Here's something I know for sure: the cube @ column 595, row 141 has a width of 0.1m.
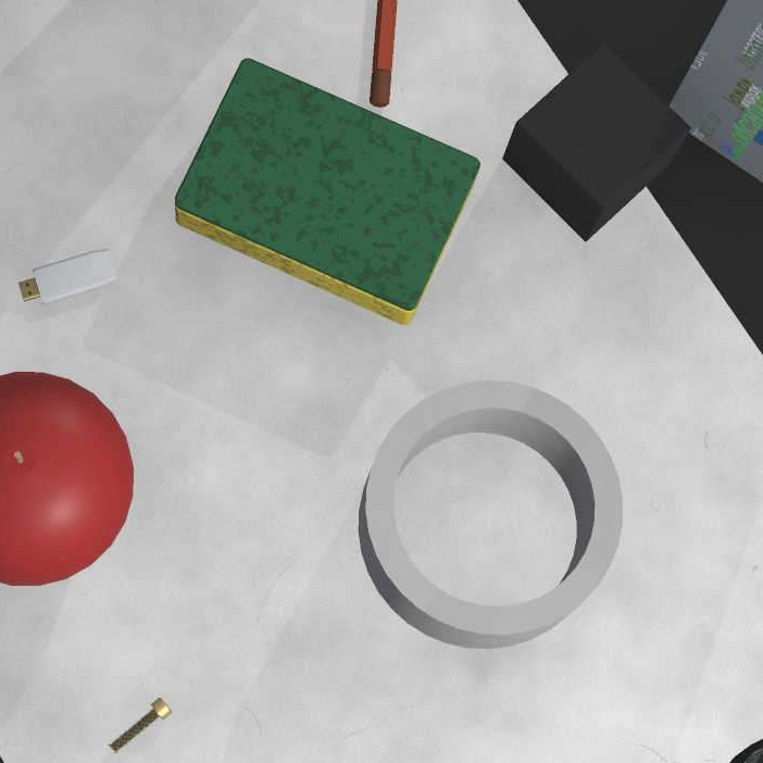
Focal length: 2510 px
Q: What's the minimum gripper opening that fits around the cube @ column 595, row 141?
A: The physical width of the cube @ column 595, row 141 comes out to 0.1m.
